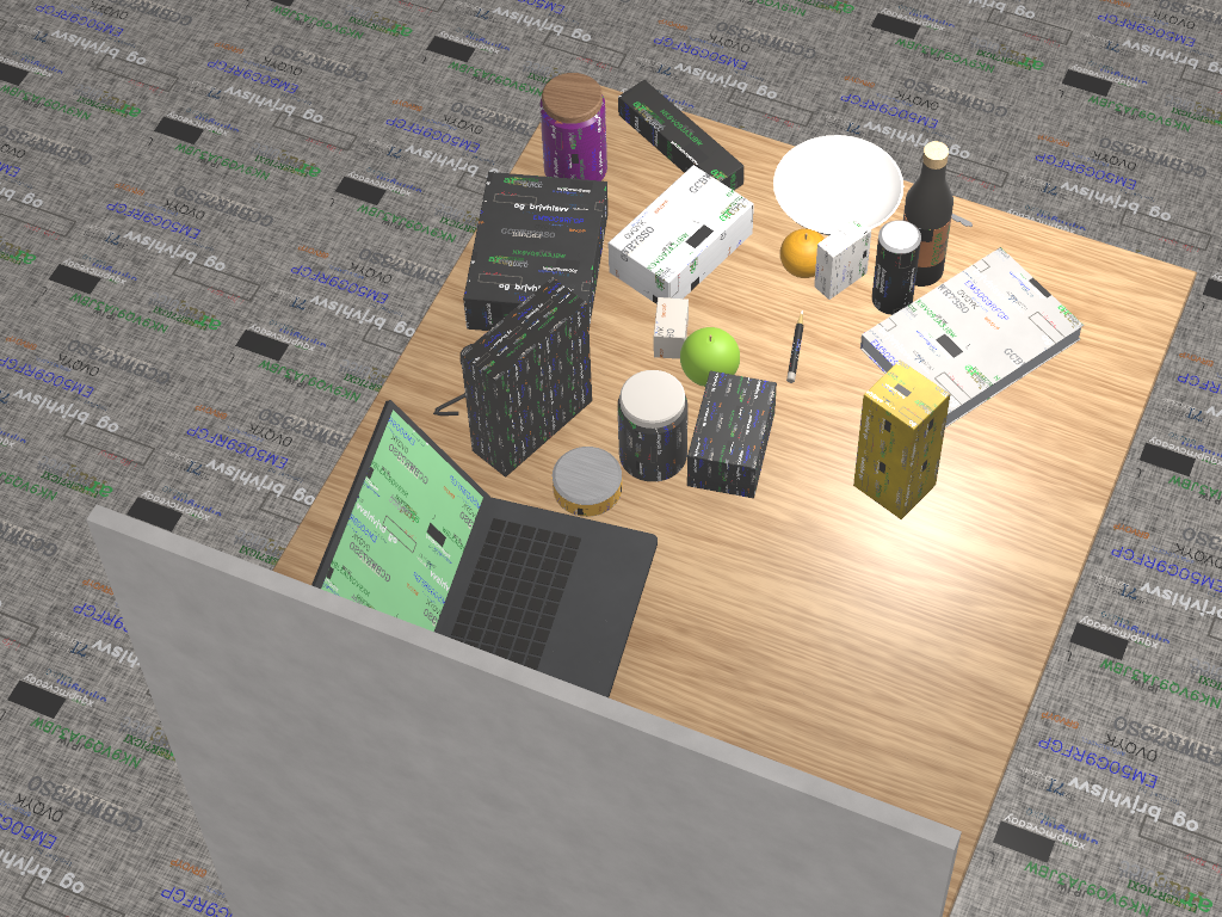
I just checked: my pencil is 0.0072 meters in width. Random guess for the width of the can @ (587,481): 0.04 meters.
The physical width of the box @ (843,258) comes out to 0.08 meters.
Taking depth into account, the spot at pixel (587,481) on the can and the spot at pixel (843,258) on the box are 0.45 meters apart.
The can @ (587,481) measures 0.08 meters across.
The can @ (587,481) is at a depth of 2.98 meters.
